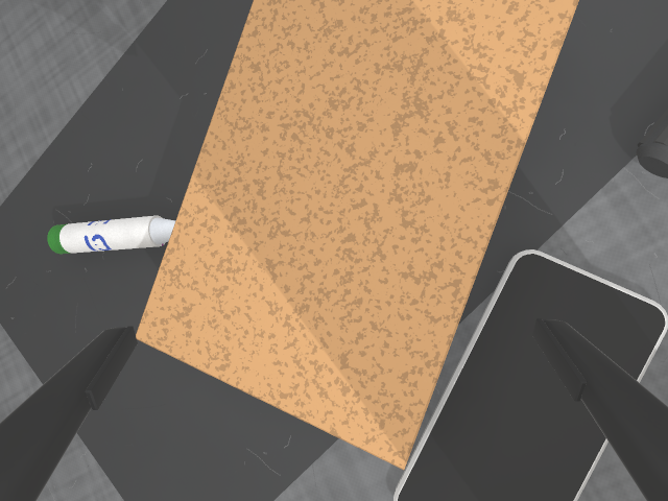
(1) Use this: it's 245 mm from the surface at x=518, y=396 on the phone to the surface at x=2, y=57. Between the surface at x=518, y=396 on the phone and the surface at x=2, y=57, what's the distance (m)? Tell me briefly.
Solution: According to the information above, 0.245 meters.
